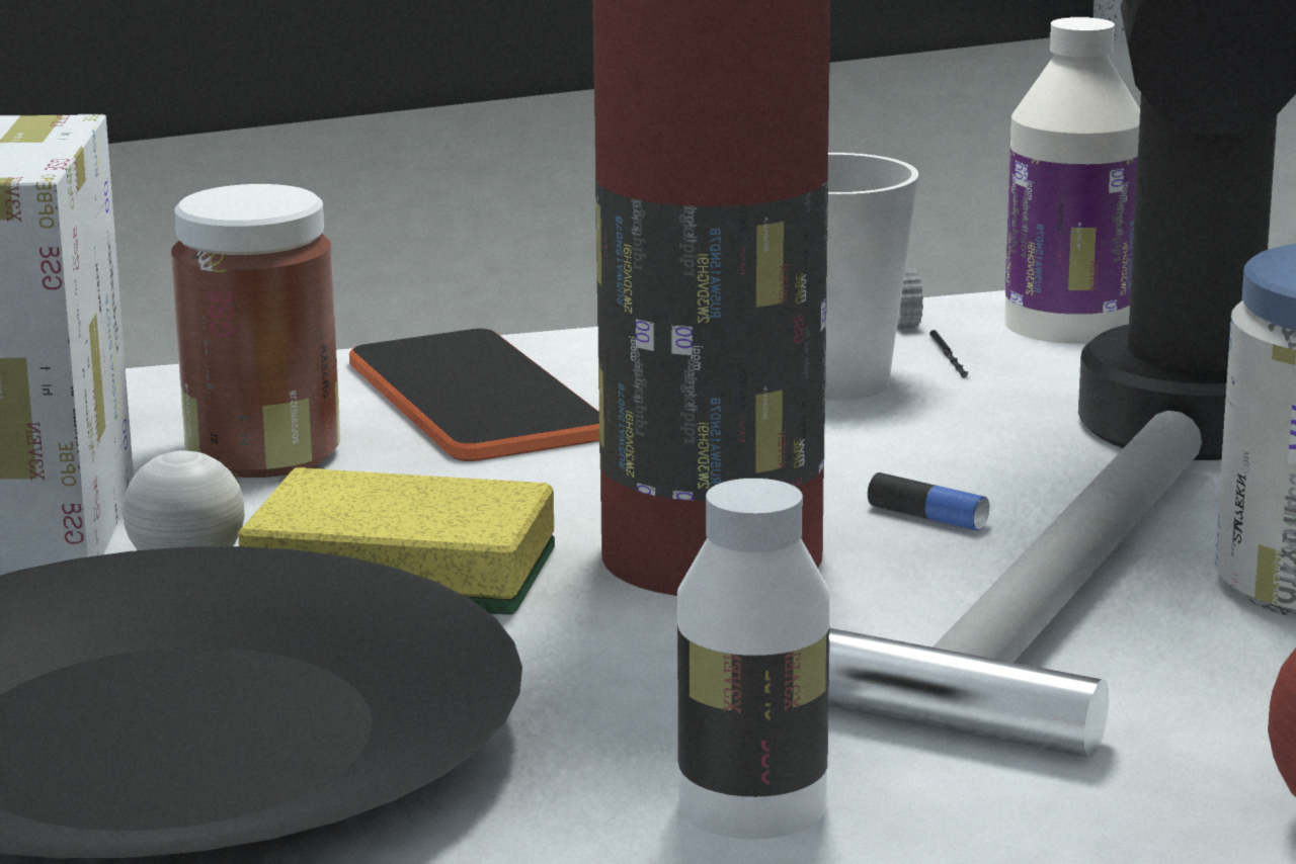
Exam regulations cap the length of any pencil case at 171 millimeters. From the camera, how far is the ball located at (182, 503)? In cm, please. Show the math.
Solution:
True size ~ 4.5 cm
Opposite edges: (124, 502), (242, 496)
Size in pixels = sqrt((242 - 124)**2 + (502 - 496)**2) = 118 px
Focal length ~ 2760 px
Depth = focal length * true size / size in pixels = 2760 * 4.5 / 118 = 105.3 cm
